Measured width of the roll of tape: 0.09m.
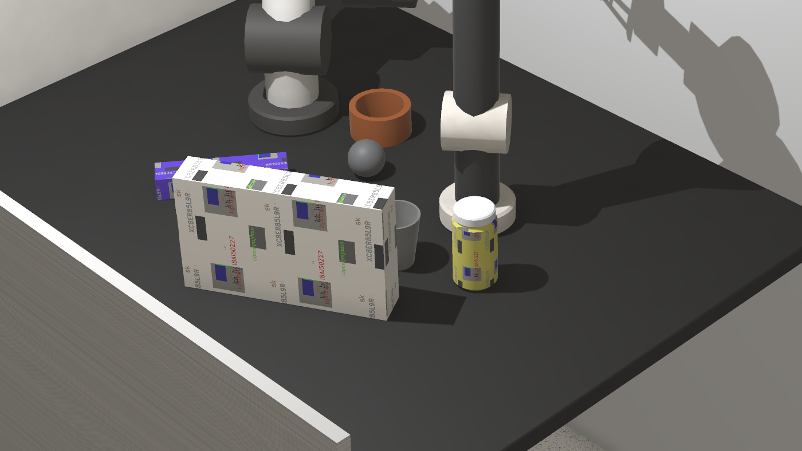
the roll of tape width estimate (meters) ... 0.09
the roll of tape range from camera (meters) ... 2.98
